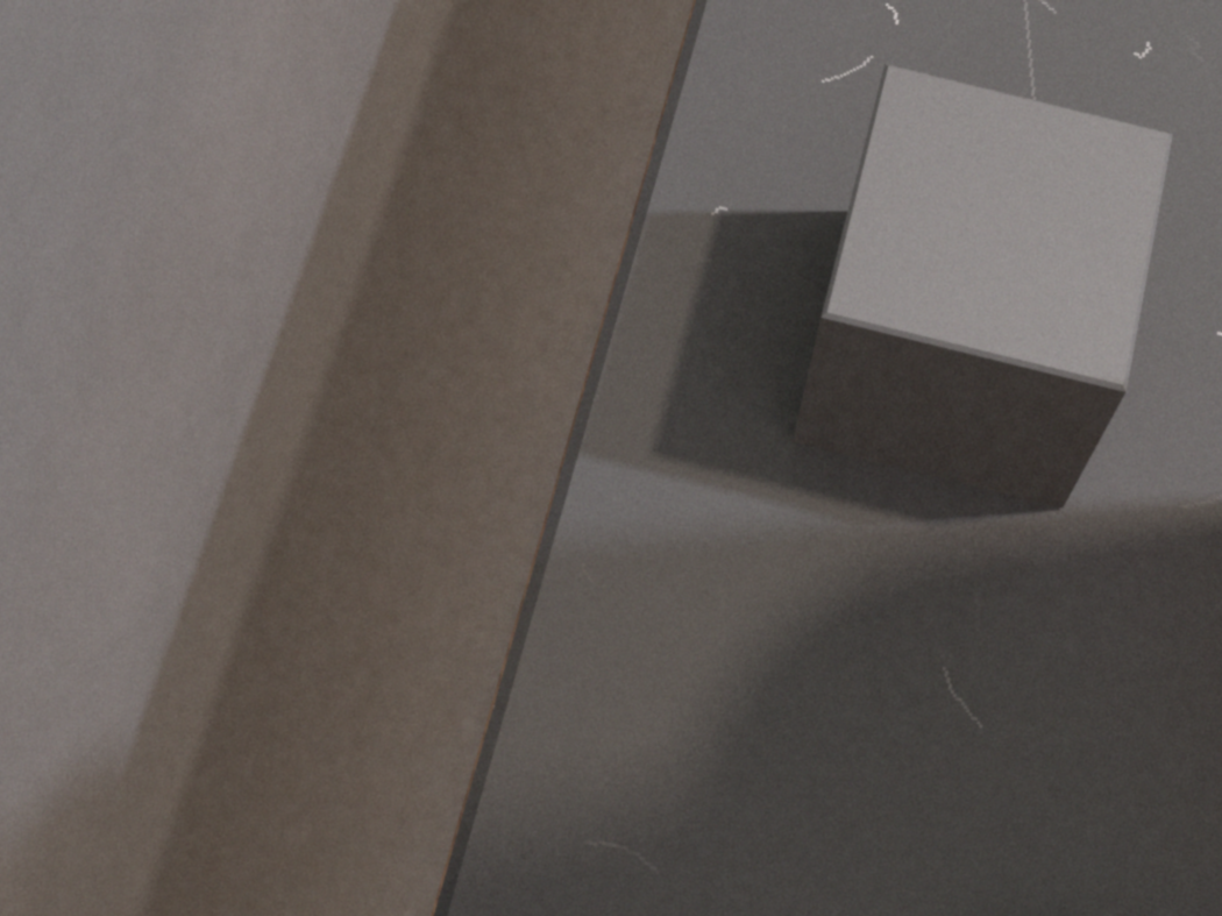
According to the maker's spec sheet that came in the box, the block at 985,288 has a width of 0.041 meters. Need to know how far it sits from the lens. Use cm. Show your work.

Physical span = 4.1 cm (given)
Edges: (838, 252), (1138, 325)
Apparent span = √((1138 − 838)² + (325 − 252)²) = 309 px
Focal length ≈ 2200 px
Distance = focal length × physical span ÷ apparent span = 2200 × 4.1 ÷ 309 = 29.2 cm
